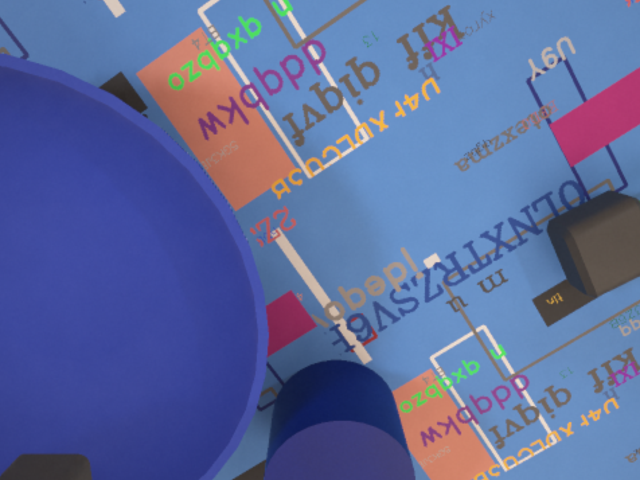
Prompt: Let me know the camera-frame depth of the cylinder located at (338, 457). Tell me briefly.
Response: That's 16.8 centimetres.

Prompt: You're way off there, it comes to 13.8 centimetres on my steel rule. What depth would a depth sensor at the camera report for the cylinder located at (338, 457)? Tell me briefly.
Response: It's 13.8 centimetres away.

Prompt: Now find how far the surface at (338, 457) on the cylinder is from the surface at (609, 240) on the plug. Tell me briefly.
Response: I get 9.6 centimetres.

